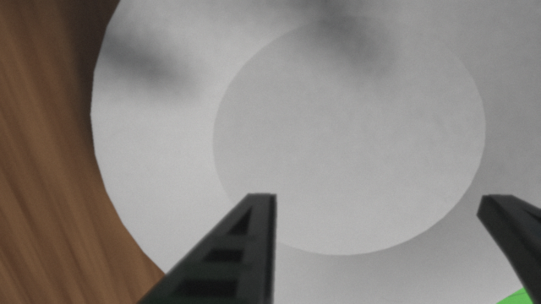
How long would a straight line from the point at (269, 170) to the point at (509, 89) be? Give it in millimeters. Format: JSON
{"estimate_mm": 70}
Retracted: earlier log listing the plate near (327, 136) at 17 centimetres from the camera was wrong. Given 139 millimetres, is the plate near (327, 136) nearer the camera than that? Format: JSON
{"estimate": true}
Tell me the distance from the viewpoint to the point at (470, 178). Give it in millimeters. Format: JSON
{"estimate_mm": 114}
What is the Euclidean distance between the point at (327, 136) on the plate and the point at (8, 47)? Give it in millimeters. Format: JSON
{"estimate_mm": 98}
